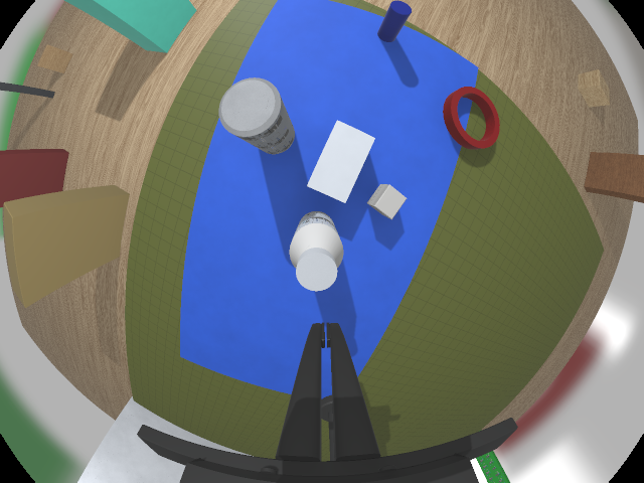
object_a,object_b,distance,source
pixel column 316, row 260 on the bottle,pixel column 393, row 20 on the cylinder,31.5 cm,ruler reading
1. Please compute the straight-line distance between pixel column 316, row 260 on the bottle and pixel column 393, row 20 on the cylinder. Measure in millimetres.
No need to estimate: it's 315 mm.
